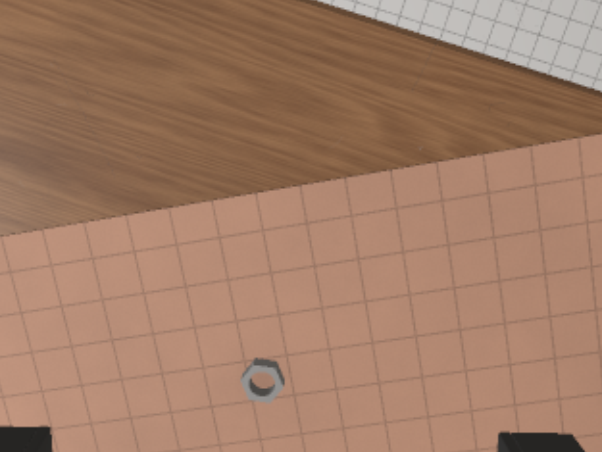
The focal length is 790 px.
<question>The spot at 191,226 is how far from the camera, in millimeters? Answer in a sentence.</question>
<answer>It's about 262 millimeters away.</answer>
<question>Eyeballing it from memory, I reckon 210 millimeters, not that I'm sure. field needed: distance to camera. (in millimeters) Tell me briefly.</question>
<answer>Close to 262 millimeters.</answer>
